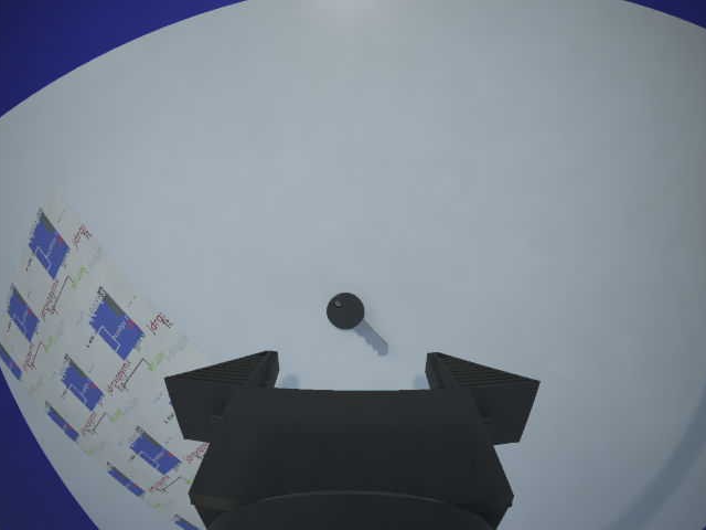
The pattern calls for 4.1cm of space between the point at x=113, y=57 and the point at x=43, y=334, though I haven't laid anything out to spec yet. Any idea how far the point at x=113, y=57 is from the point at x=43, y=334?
22.1cm.
